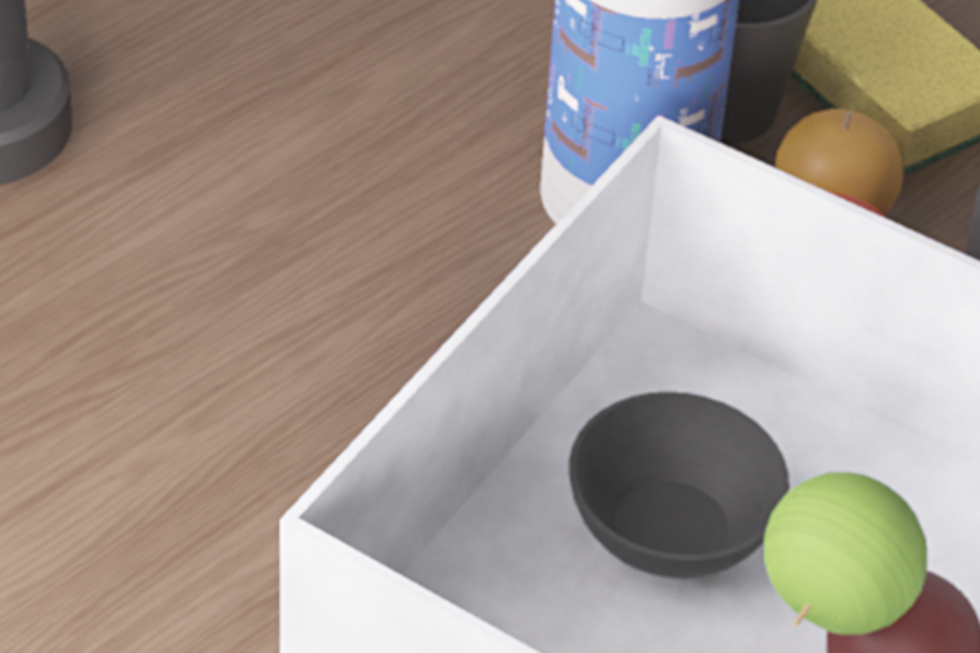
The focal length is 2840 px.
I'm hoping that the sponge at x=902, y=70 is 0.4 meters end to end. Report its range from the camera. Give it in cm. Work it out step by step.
Actual size ≈ 11.2 cm
Opposite edges: (816, 6), (975, 143)
Apparent size = √((975 - 816)² + (143 - 6)²) = 210 px
Depth = focal length × actual size / apparent size = 2840 × 11.2 / 210 = 151.5 cm
